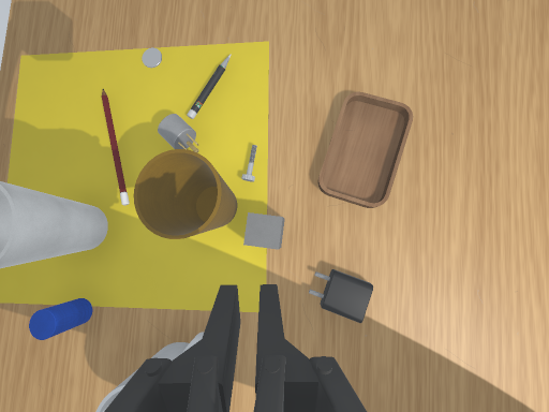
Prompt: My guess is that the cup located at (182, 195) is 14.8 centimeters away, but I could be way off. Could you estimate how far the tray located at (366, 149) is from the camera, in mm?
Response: 297 mm

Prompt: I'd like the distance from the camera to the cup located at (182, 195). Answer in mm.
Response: 277 mm

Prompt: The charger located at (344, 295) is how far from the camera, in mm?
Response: 266 mm

